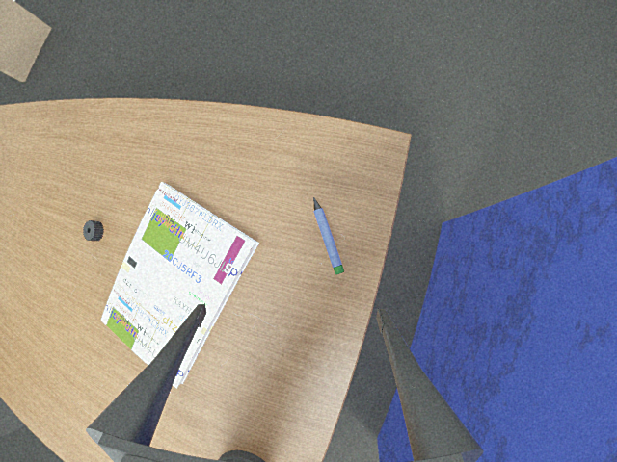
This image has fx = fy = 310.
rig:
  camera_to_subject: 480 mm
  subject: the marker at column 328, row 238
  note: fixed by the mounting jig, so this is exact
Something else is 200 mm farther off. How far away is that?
680 mm
